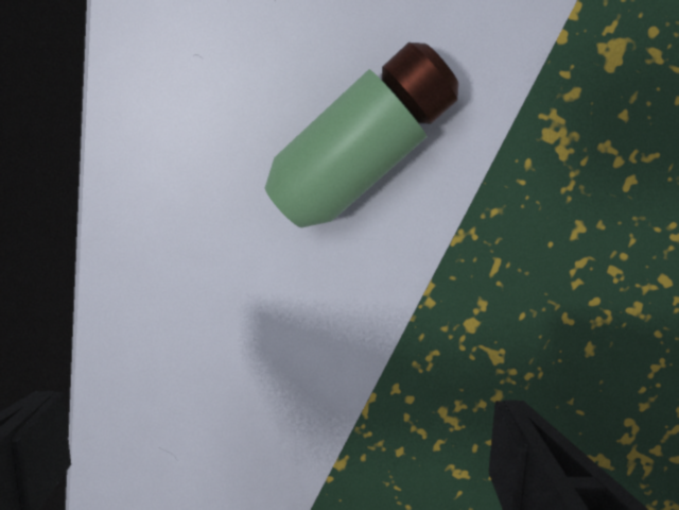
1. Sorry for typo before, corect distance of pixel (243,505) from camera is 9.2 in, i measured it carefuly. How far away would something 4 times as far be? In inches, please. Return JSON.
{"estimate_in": 36.8}
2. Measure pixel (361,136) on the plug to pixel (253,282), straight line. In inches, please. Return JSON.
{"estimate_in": 2.7}
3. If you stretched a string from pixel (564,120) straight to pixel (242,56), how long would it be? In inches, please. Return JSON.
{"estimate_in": 4.2}
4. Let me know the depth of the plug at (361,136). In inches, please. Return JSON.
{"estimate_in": 6.8}
